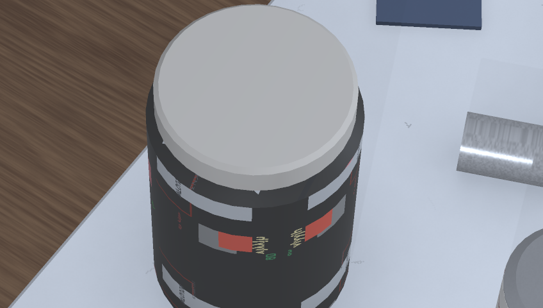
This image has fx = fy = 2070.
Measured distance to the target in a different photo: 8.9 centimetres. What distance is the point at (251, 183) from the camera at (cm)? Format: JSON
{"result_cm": 77.1}

